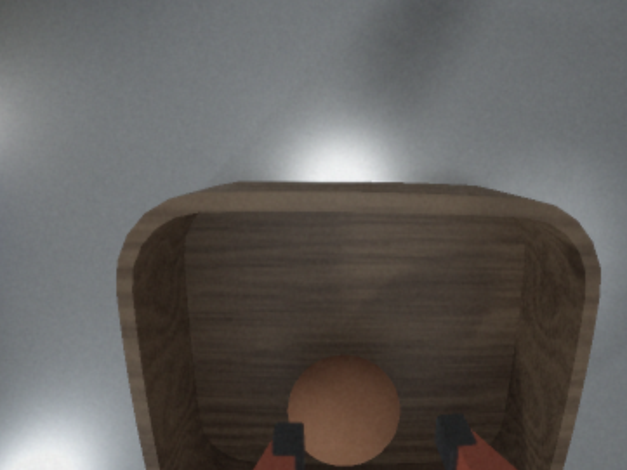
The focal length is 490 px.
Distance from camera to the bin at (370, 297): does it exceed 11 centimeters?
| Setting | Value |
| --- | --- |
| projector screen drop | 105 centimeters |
Yes.

